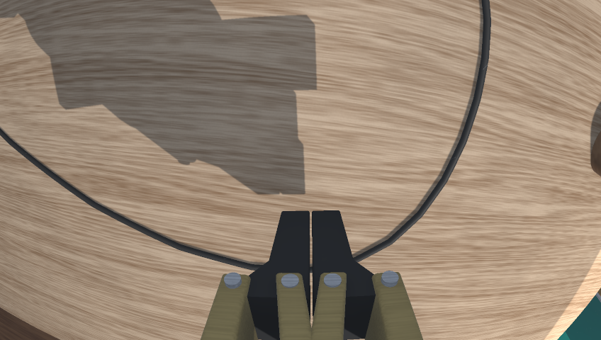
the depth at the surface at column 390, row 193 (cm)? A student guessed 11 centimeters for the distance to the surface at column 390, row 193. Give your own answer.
13.2 centimeters.
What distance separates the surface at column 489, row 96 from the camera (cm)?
11 centimeters.
